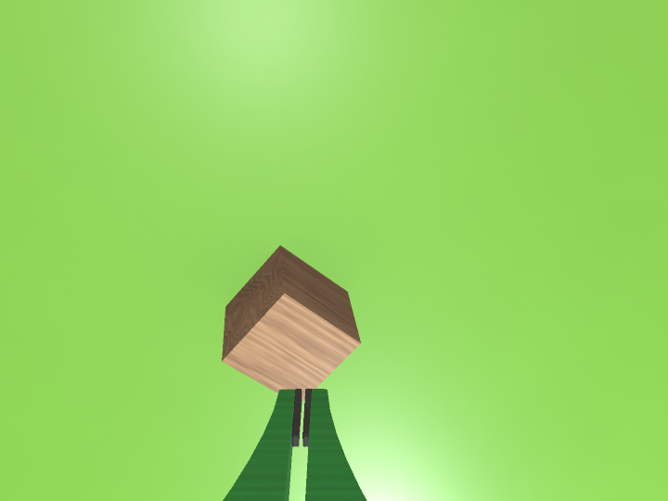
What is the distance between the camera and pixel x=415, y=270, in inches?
roughly 9.8 in
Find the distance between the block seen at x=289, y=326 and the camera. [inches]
roughly 8.3 in
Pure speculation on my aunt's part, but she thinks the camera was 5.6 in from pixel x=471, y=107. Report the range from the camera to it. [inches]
roughly 8.6 in
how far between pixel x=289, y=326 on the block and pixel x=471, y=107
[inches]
roughly 4 in
